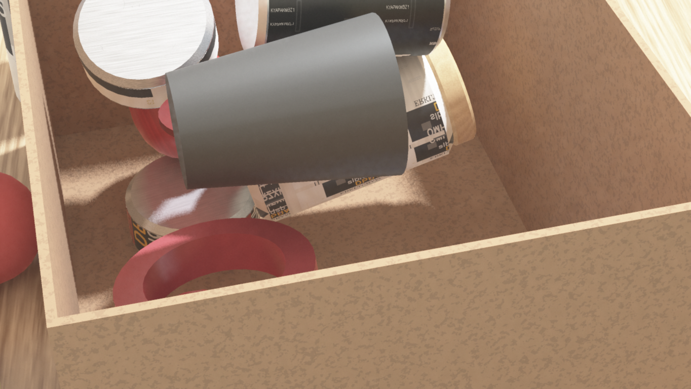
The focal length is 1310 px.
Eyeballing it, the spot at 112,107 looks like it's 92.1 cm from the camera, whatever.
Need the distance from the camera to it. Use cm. It's about 93.2 cm away.
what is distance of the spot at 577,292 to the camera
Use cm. It's about 57 cm away.
